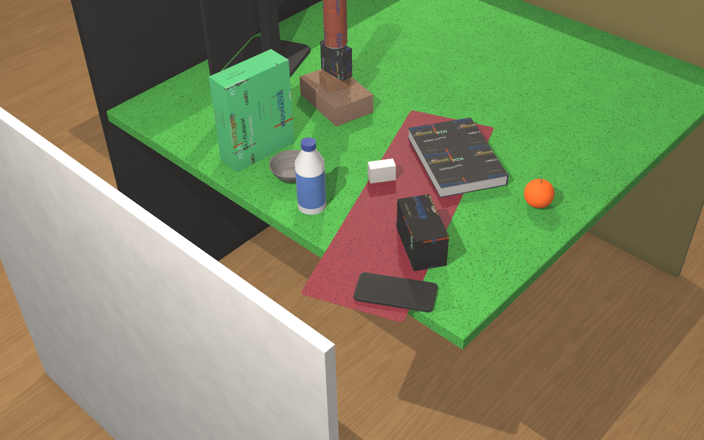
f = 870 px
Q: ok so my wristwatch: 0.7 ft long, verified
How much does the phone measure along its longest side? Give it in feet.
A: I make the phone about 0.5 ft.
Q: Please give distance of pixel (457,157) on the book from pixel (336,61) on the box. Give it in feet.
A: Around 1.2 ft.
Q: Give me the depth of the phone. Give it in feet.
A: Somewhere near 5.3 ft.
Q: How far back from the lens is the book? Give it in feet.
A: That's 6.2 ft.
